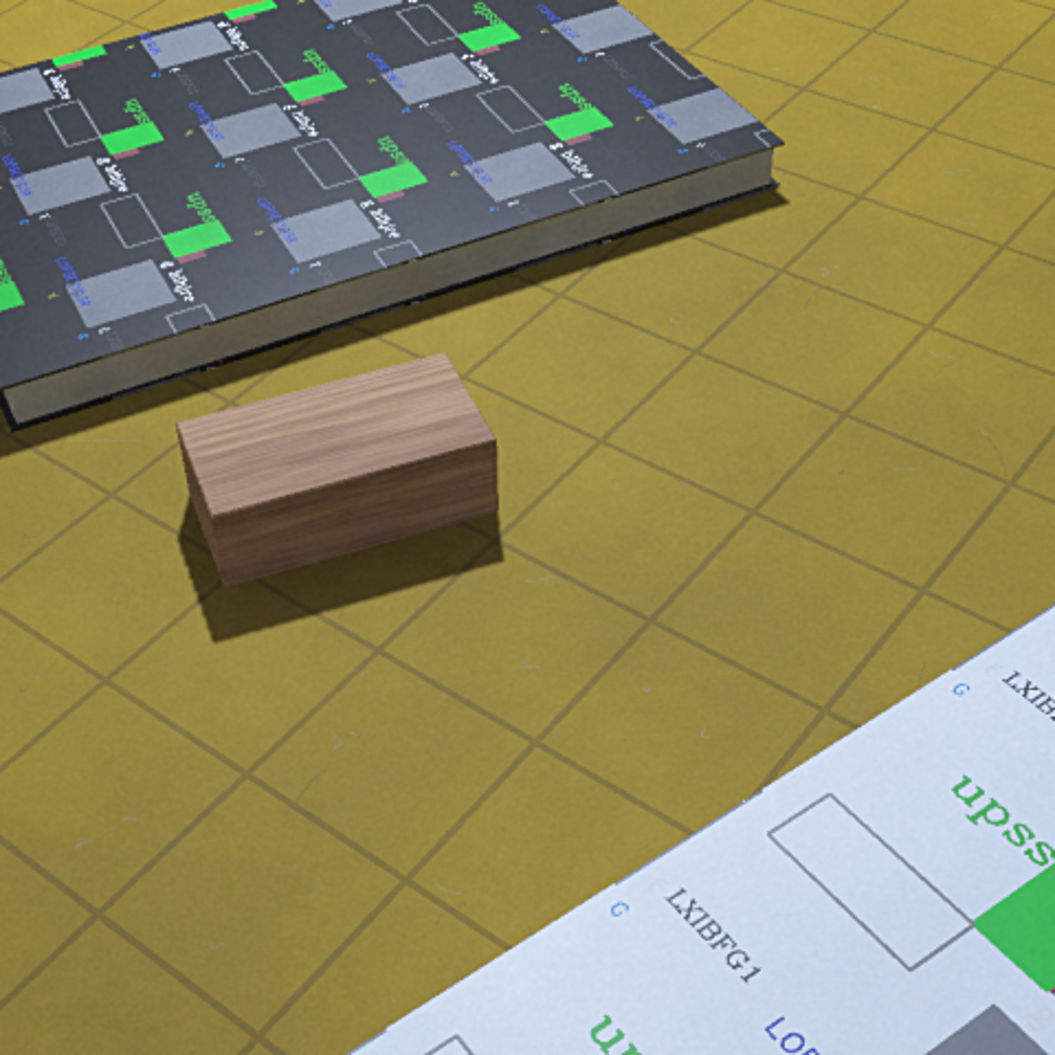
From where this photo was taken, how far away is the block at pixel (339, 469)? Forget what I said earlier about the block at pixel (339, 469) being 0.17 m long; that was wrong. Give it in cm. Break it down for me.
Real size ≈ 6.3 cm
Edges: (193, 507), (486, 425)
Apparent size = √((486 - 193)² + (507 - 425)²) = 304 px
Focal length ≈ 1730 px
Depth = focal length · real size / apparent size = 1730 · 6.3 / 304 = 35.9 cm
